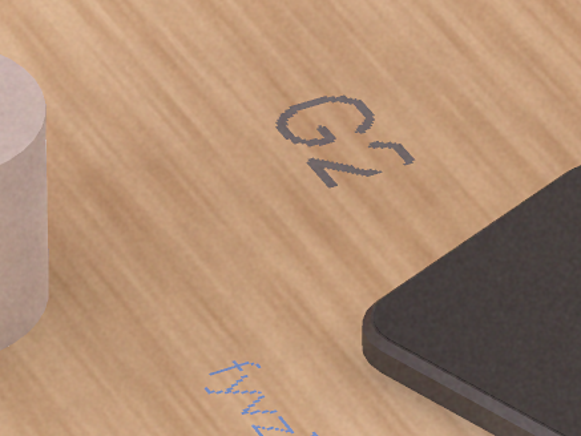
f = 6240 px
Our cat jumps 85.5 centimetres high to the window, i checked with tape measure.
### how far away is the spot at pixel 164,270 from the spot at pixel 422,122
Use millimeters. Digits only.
68

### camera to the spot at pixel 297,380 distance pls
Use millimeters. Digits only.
1138

